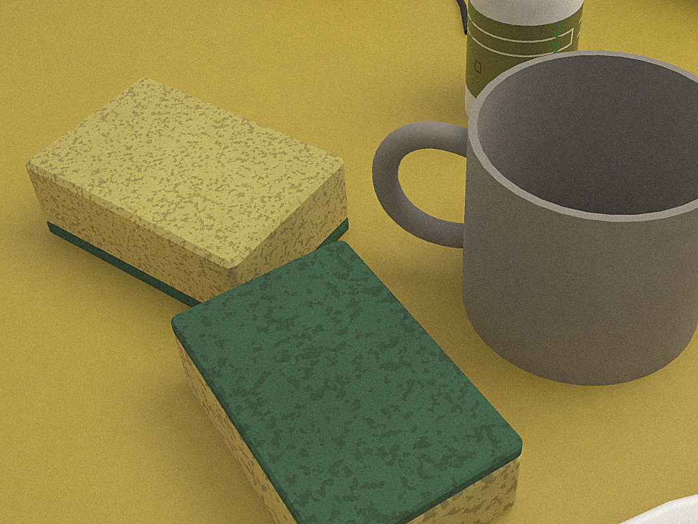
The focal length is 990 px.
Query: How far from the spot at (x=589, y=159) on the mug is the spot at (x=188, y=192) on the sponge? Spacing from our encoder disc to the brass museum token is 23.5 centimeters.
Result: Roughly 15.8 centimeters in a straight line.
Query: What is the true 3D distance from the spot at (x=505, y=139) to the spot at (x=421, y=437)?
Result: My estimate is 12.7 centimeters.
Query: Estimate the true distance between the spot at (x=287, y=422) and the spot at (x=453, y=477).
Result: My estimate is 5.4 centimeters.
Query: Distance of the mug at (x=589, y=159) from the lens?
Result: I'd estimate 39.1 centimeters.
